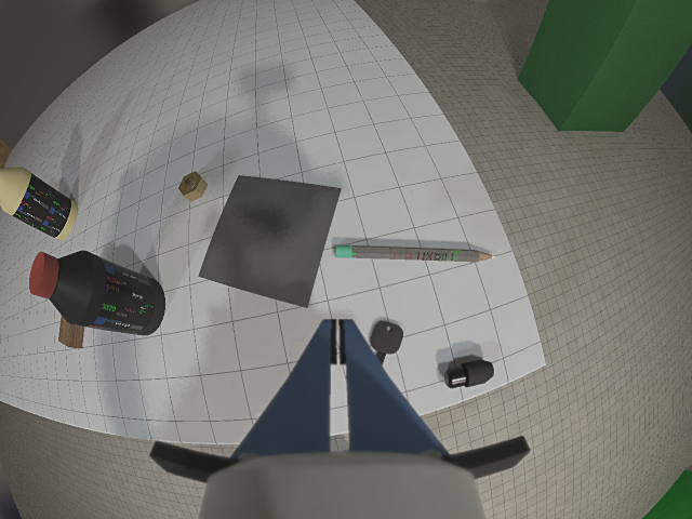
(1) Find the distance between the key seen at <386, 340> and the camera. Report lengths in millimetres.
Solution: 188 millimetres
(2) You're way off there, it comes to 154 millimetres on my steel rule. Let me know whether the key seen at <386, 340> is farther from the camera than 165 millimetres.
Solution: No
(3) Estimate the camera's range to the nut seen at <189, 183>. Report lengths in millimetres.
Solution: 200 millimetres
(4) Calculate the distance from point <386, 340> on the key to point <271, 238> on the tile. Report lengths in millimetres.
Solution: 99 millimetres
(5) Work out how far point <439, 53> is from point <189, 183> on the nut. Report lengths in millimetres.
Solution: 1415 millimetres
